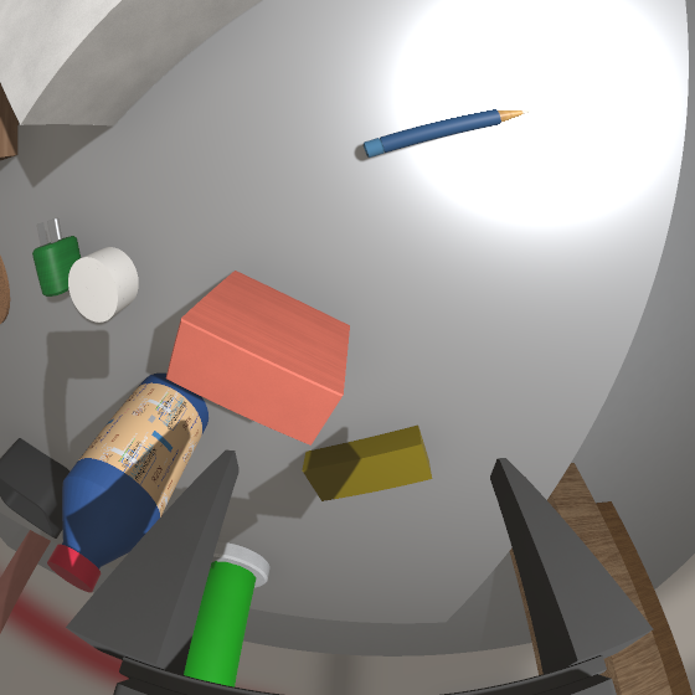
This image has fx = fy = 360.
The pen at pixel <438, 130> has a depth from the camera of 164 millimeters.
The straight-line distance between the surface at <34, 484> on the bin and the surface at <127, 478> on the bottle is 285 millimeters.
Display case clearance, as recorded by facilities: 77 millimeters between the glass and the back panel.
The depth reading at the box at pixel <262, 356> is 156 millimeters.
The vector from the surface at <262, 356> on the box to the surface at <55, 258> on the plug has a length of 172 millimeters.
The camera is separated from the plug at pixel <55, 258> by 181 millimeters.
